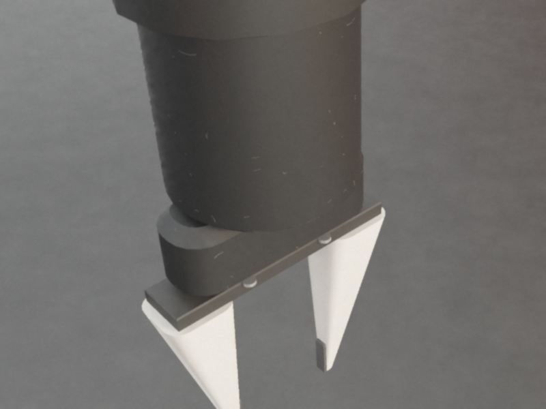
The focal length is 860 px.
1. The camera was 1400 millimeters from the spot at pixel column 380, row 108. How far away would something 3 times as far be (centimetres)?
420
